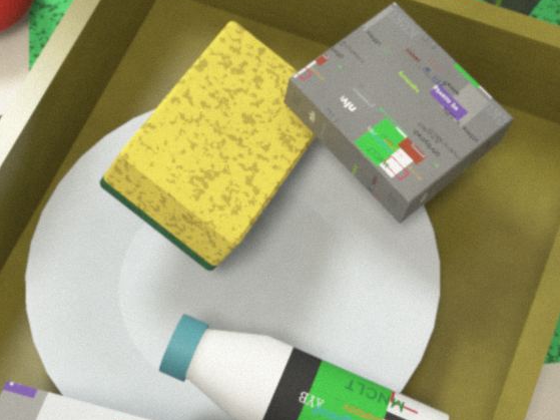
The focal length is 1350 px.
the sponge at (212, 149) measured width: 2.9 inches
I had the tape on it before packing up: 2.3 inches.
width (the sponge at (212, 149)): 2.3 inches
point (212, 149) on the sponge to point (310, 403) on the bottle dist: 4.3 inches
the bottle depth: 19.6 inches
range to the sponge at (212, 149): 21.4 inches
